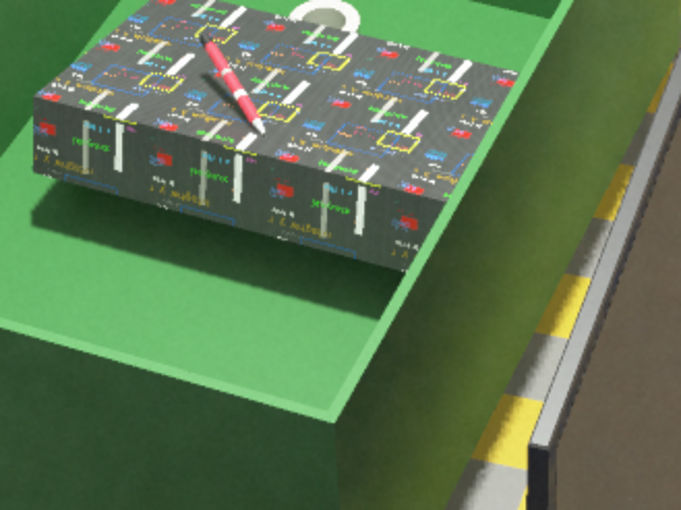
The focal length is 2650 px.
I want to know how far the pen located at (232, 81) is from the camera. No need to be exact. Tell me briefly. Close to 6 ft.
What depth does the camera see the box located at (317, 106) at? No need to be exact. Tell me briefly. 6 ft.
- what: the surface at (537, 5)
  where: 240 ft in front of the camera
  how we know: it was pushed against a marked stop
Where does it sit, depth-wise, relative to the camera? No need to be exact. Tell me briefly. Roughly 6 ft. The 240 ft figure must have the wrong number or unit.
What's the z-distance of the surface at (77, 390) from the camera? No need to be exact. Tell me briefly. About 5 ft.
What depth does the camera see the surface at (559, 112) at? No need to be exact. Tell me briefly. Roughly 5 ft.
